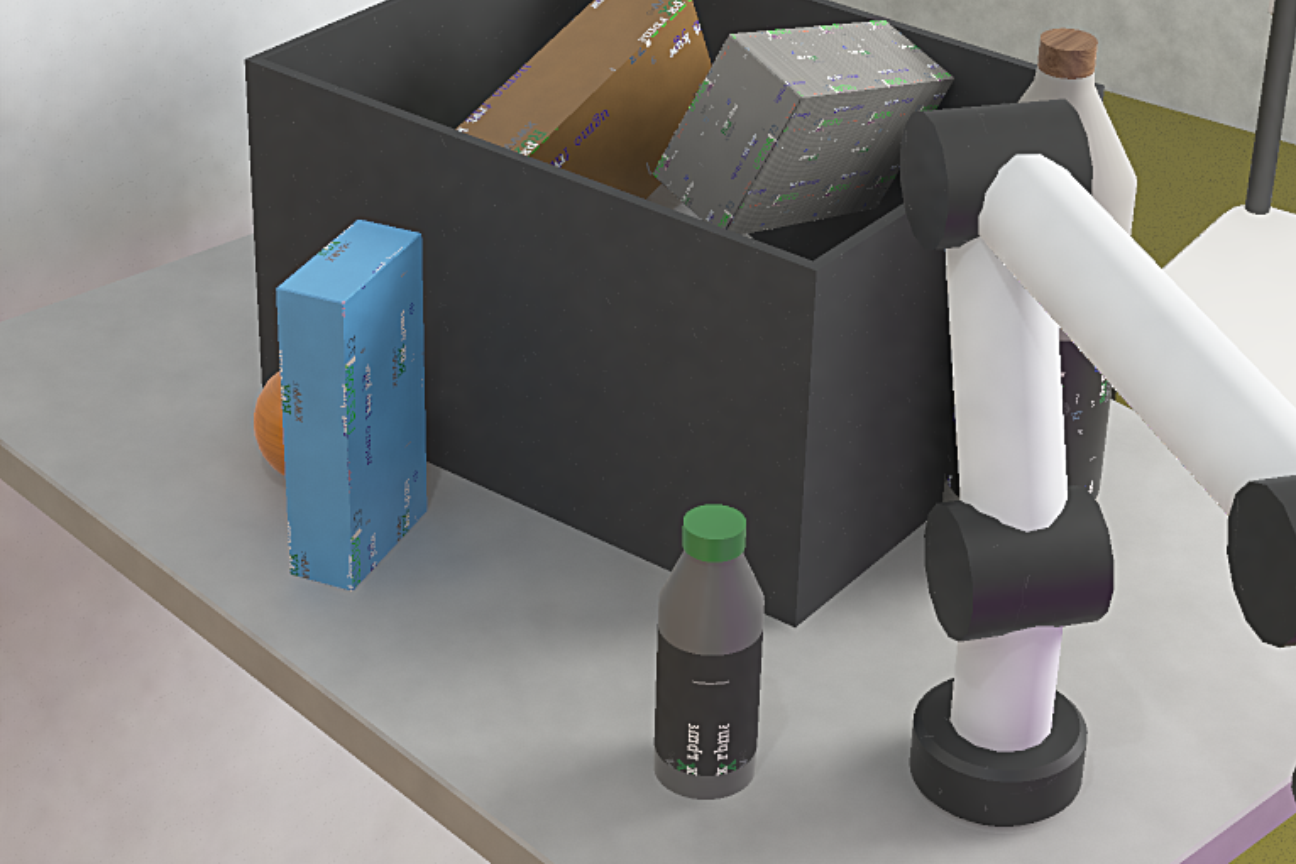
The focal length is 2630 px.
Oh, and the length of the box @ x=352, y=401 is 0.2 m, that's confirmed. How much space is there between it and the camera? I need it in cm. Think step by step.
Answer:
True size ≈ 20.0 cm (your figure)
Opposite edges: (348, 229), (355, 587)
Size in pixels = √((355 − 348)² + (587 − 229)²) = 358 px
Depth = focal length × true size ÷ size in pixels = 2630 × 20.0 ÷ 358 = 146.9 cm
